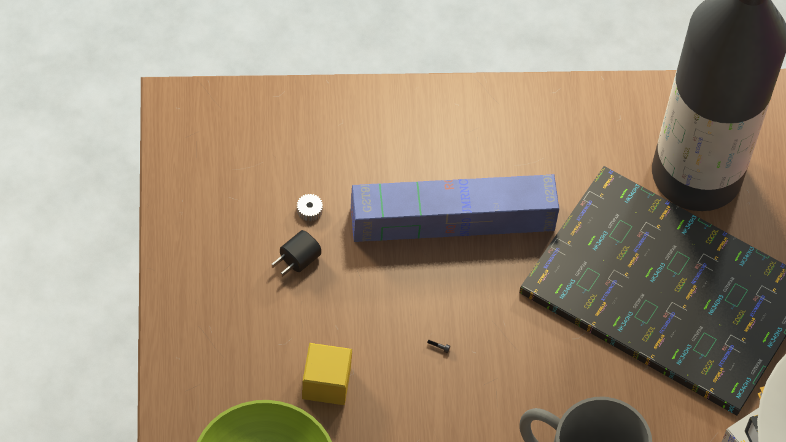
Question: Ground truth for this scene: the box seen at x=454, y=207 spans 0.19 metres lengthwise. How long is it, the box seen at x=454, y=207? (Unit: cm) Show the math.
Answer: Physical size = 19.0 cm, as given
No estimate is needed, so the answer is 19.0 cm.
